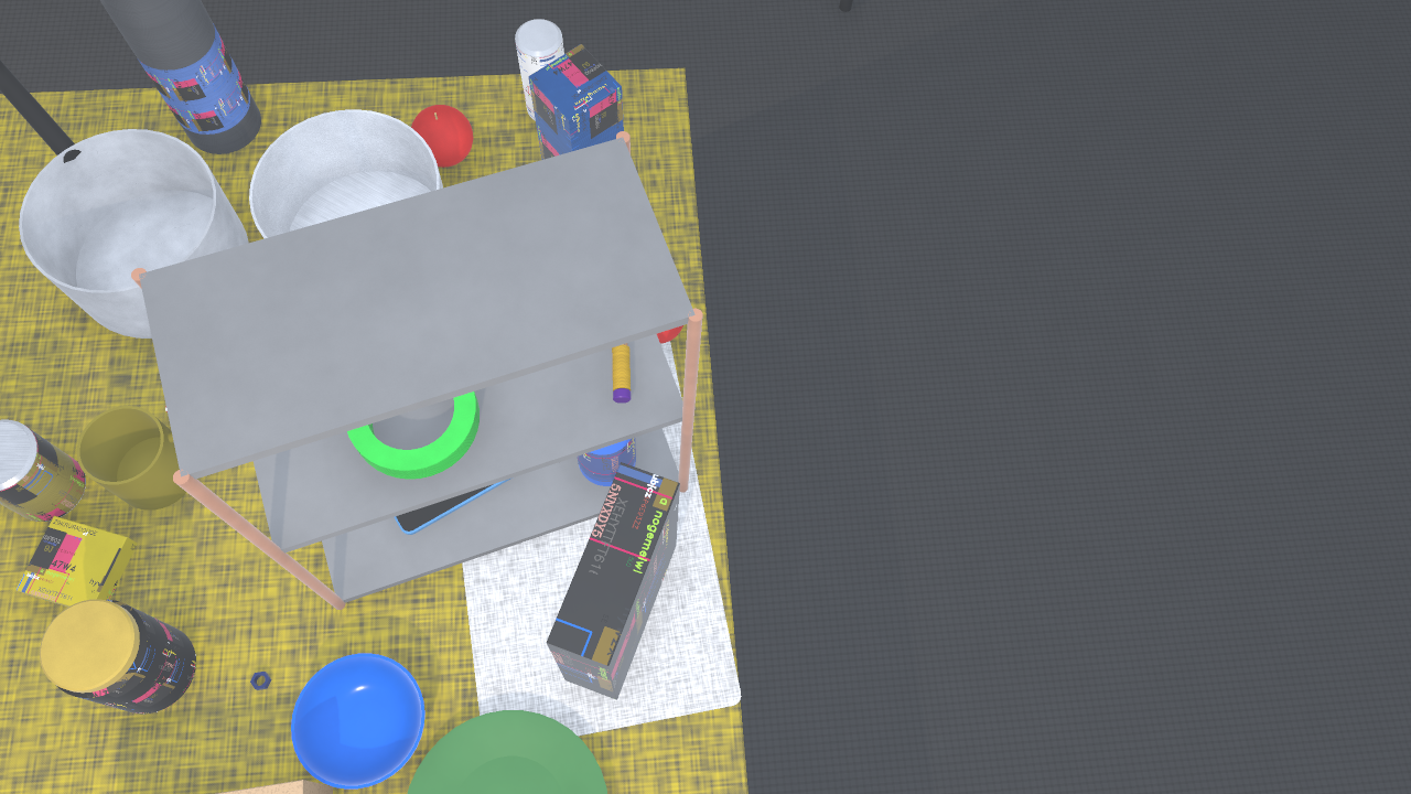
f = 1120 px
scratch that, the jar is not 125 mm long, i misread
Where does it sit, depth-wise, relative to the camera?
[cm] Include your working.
Real size ≈ 14.7 cm
Edges: (44, 634), (193, 676)
Apparent size = sqrt((193 - 44)^2 + (676 - 634)^2) = 155 px
Depth = focal length * real size / apparent size = 1120 * 14.7 / 155 = 106.2 cm
